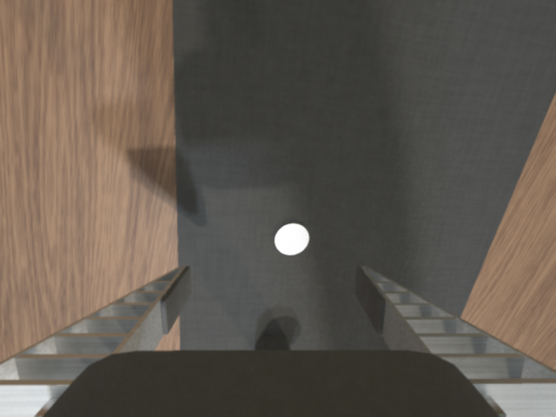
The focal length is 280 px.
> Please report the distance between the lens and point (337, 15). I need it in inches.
6 in
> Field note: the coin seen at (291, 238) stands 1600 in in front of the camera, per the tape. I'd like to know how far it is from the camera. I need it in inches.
About 8 in, going by the photo. Is 1600 in a typo?
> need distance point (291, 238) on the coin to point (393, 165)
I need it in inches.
3 in
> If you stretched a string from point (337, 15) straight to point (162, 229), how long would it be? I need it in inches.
6 in
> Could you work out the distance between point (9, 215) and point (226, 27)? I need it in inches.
6 in
